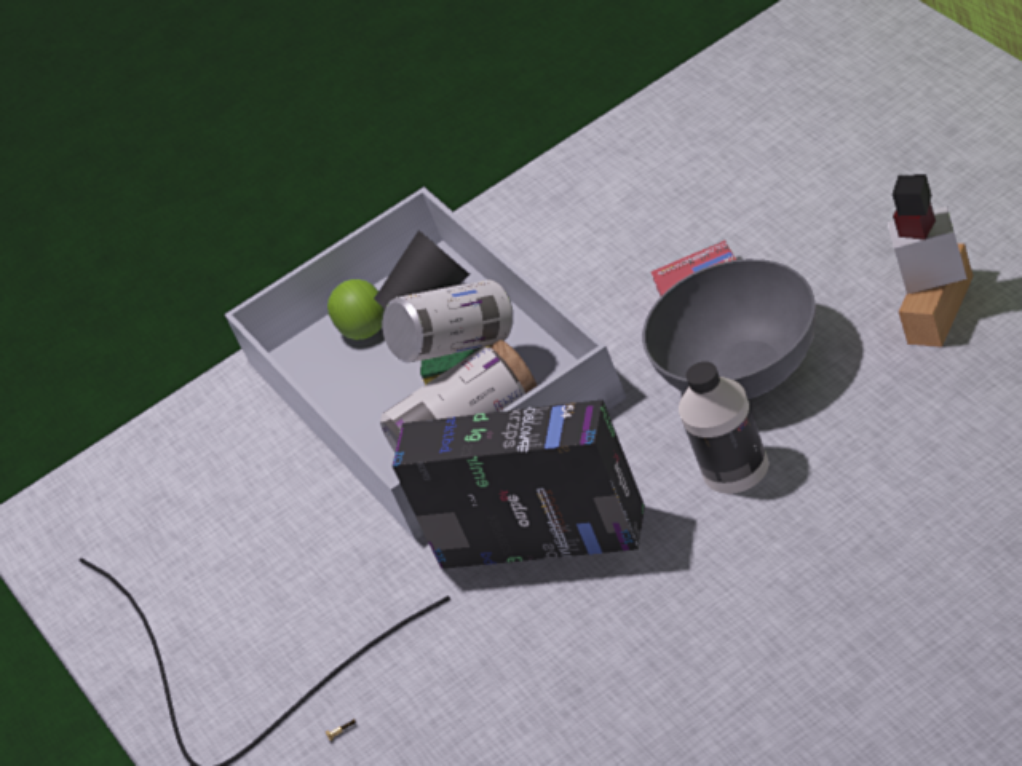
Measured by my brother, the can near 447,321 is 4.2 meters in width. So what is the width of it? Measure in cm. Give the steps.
4.2 meters can't be right, so I'll go by the picture.
Depth ≈ 277.3 cm
Opposite edges: (441, 288), (454, 351)
Span in the image = √((454 - 441)² + (351 - 288)²) = 64 px
Focal length ≈ 2770 px
Physical span = depth · span in the image / focal length = 277.3 · 64 / 2770 = 6.4 cm
